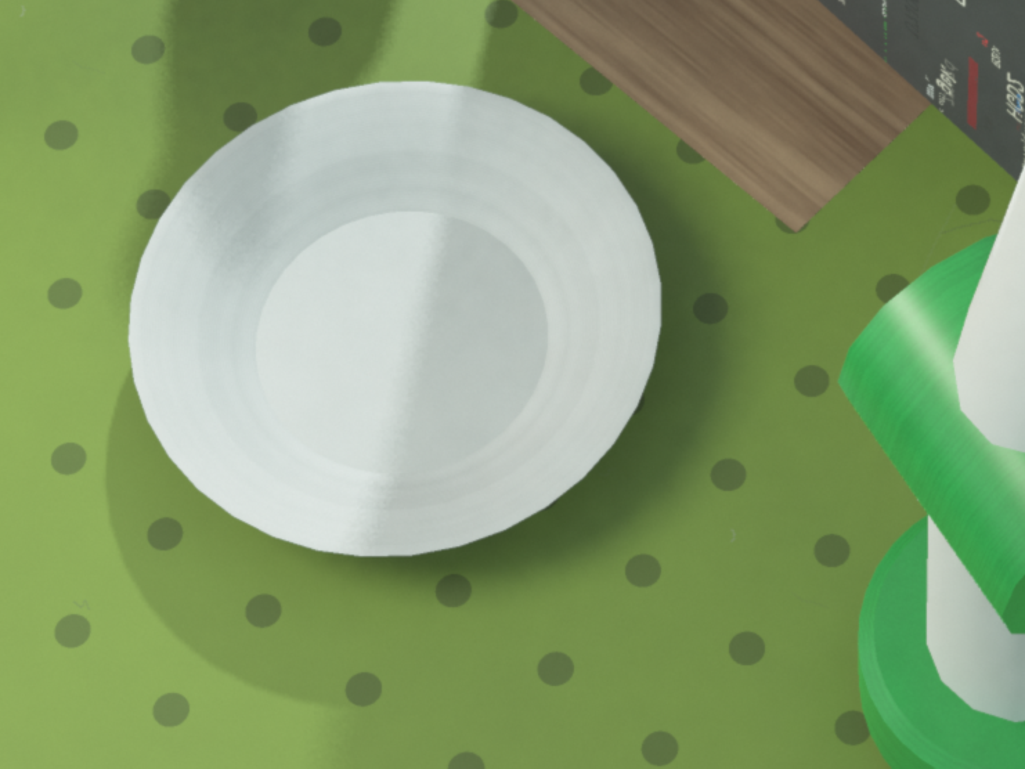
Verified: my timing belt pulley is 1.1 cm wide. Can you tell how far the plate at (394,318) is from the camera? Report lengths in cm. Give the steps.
Physical size: about 14.0 cm
Edges: (130, 318), (660, 318)
Size in pixels = 660 - 130 = 530 px
Focal length: about 4110 px
Distance from the camera = focal length * physical size / size in pixels = 4110 * 14.0 / 530 = 108.6 cm
